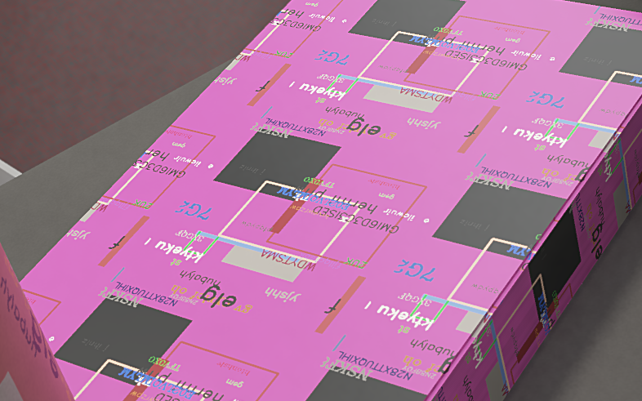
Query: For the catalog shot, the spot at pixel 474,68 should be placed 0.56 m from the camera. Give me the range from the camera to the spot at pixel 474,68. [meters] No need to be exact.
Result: Looks like 0.46 m.
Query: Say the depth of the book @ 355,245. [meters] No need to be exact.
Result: Estimated at 0.41 m.
